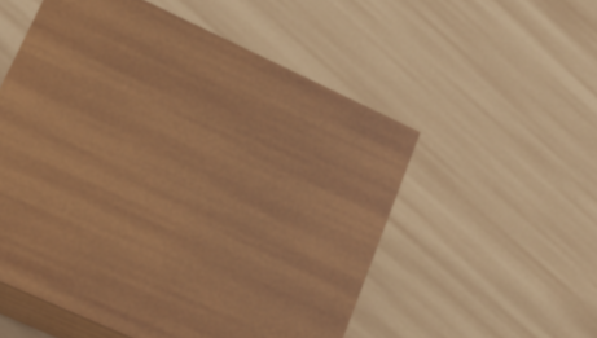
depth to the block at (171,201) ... 178 mm
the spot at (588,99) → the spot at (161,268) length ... 147 mm
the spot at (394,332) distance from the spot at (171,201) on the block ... 94 mm
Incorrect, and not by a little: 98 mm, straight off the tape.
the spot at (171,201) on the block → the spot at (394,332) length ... 98 mm
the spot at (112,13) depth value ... 189 mm
